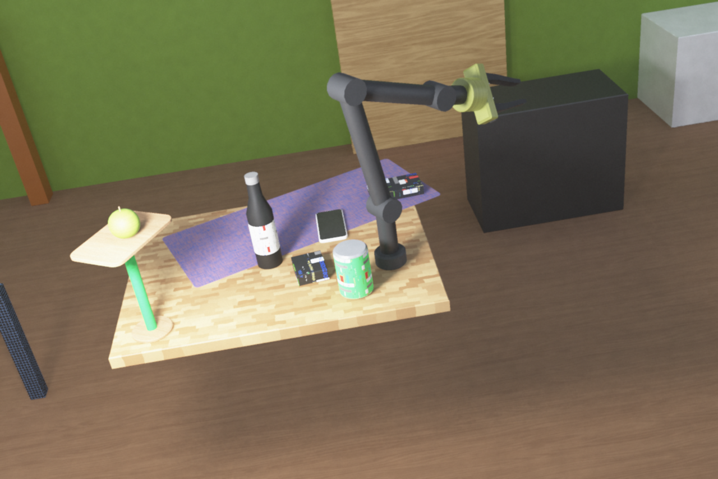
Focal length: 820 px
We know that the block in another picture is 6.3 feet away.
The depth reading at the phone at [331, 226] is 6.6 feet.
